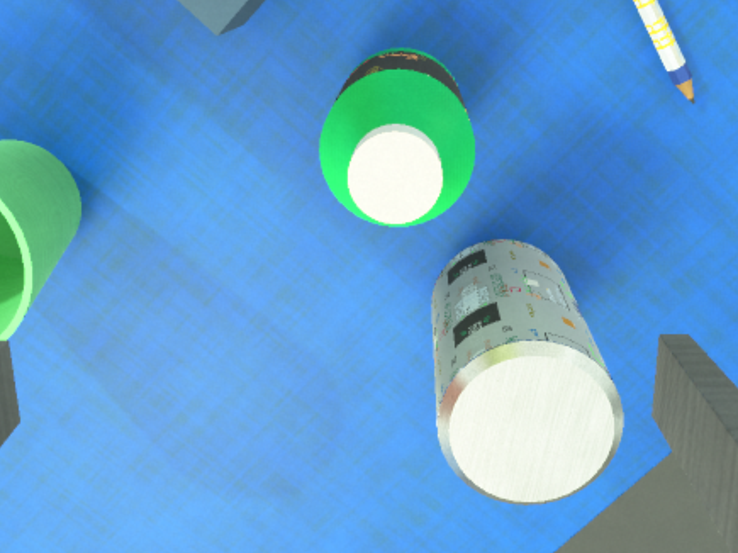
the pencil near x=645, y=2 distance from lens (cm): 36.9
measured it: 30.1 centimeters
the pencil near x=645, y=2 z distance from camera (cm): 30.1
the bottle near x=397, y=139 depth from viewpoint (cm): 22.4
